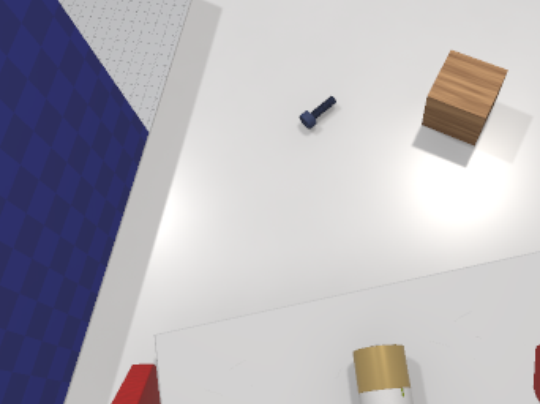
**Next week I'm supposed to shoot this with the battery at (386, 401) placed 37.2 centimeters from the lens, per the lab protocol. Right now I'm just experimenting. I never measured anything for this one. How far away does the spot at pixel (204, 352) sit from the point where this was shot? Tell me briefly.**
Roughly 33 centimeters.

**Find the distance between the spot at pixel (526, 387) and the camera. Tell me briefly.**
It's roughly 30.1 centimeters from the lens.

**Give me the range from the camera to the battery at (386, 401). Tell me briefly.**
It's about 28.4 centimeters away.

